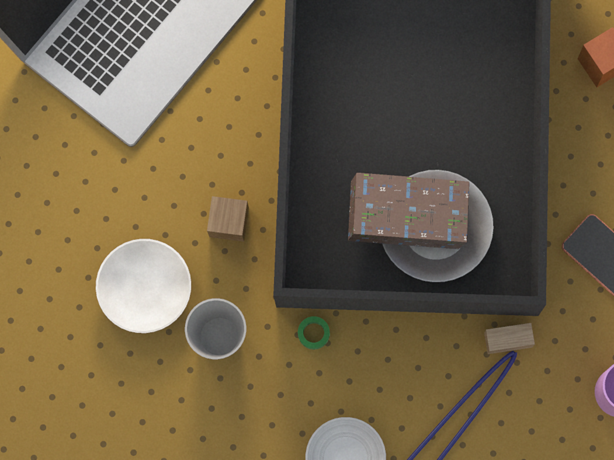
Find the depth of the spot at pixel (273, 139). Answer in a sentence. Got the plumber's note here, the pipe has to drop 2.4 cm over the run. It's 308 cm away.
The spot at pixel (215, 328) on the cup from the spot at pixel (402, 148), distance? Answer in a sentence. That's roughly 40 cm.
